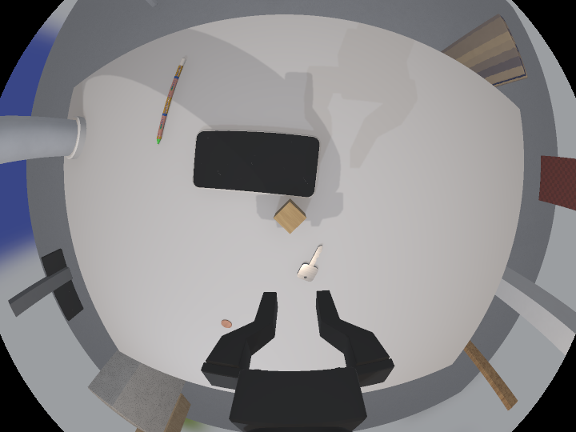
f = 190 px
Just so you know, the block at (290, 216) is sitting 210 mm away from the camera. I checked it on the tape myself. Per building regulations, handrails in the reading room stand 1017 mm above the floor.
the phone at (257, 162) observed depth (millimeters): 215
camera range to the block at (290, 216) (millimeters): 210
